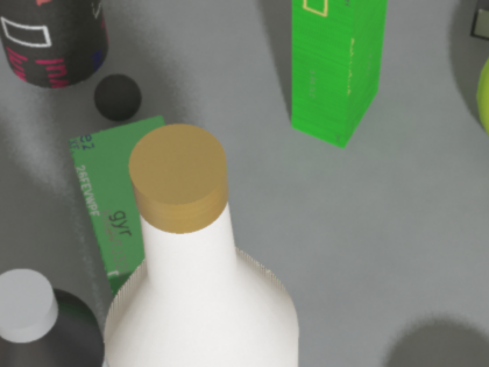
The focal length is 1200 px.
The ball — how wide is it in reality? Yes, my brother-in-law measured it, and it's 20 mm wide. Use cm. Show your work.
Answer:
Real span = 2.0 cm (as stated)
Answer: 2.0 cm
